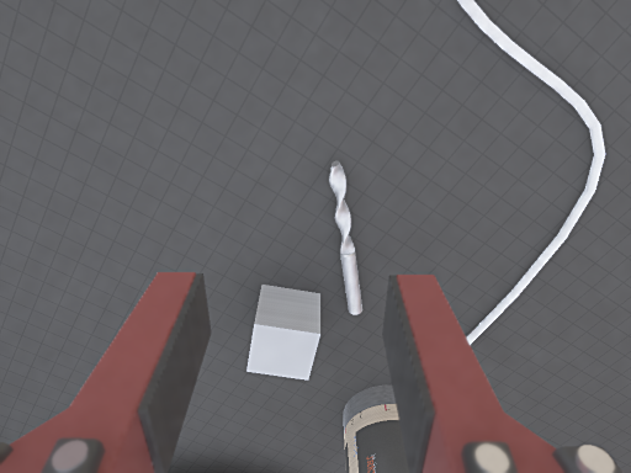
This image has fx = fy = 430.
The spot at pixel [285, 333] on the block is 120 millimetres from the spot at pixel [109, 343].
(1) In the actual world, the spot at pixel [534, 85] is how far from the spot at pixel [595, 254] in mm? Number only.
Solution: 100
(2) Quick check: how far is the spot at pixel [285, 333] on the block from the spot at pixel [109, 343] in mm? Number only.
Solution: 120
